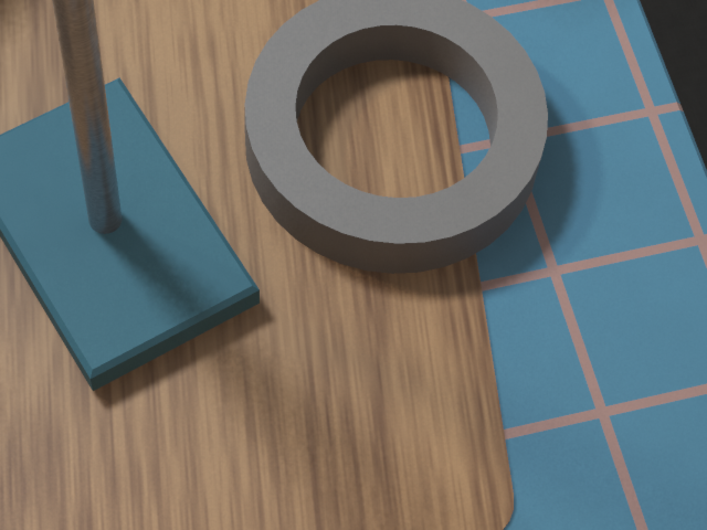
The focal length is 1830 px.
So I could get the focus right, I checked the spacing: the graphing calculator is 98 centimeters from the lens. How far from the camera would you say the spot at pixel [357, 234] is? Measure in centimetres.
66.1

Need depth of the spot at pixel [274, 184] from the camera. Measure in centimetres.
66.9

